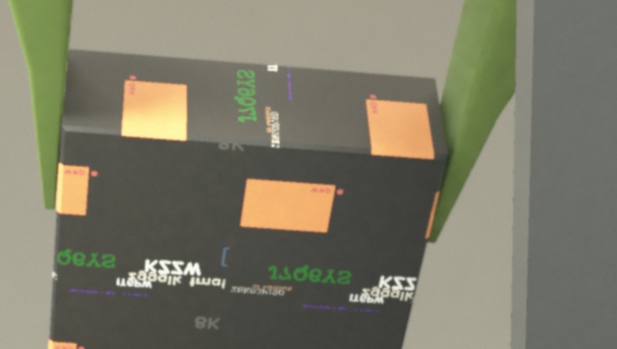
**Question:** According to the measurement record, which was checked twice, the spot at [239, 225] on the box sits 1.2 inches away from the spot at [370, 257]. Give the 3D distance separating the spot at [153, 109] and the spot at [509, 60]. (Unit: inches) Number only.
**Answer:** 3

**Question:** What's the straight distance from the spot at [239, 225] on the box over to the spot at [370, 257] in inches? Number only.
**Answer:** 1.2

